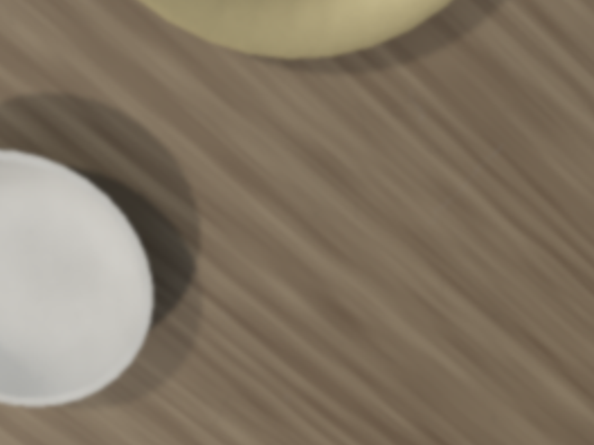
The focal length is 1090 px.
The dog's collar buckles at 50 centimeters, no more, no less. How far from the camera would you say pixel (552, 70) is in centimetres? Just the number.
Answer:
35.2
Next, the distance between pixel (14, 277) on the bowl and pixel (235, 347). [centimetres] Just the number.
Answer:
8.2
